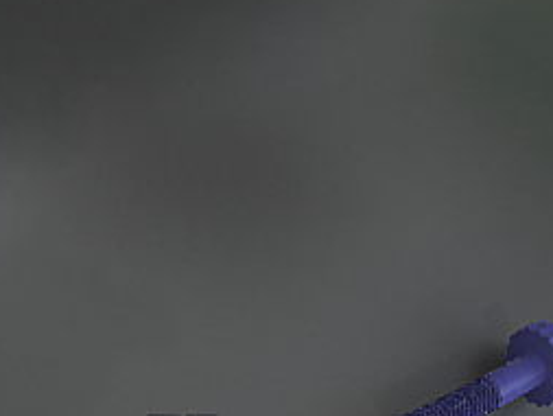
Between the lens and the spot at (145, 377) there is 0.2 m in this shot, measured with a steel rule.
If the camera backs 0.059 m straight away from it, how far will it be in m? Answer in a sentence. That comes to 0.259 m.
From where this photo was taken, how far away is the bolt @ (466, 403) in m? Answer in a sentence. Along the camera's viewing axis, the bolt @ (466, 403) is 0.198 m out.
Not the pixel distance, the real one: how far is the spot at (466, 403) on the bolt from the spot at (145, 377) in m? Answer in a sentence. The 3D distance between the spot at (466, 403) on the bolt and the spot at (145, 377) comes to 0.125 m.
